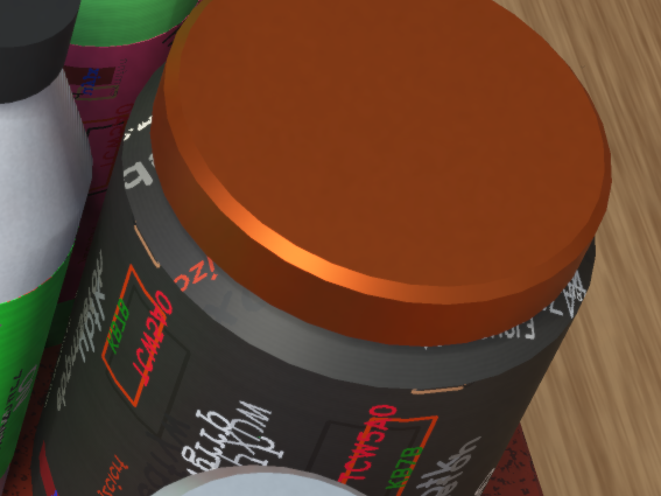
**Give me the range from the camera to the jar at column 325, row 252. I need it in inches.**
16.3

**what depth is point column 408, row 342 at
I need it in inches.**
16.7

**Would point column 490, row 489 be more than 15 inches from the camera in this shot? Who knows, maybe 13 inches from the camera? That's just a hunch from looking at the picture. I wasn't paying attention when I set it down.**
Yes

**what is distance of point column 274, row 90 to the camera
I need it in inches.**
17.1

